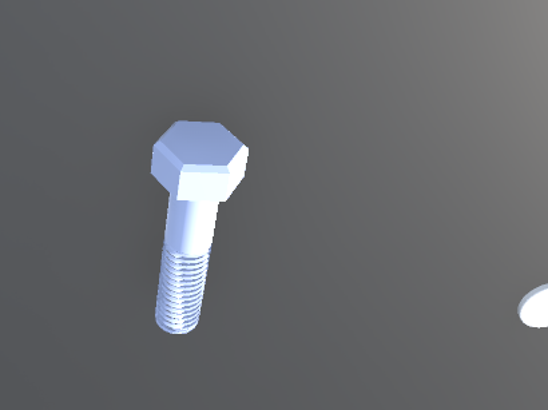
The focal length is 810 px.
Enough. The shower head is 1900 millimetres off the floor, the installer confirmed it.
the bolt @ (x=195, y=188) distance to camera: 177 millimetres
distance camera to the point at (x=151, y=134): 188 millimetres
